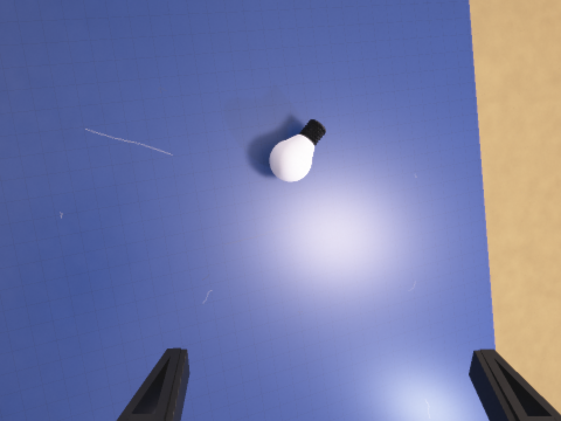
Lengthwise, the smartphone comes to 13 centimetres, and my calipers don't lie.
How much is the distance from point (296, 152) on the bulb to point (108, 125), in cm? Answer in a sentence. Going straight from point (296, 152) on the bulb to point (108, 125) covers 11.5 centimetres.
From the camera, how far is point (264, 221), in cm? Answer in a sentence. The distance from the camera to point (264, 221) is 35.4 centimetres.
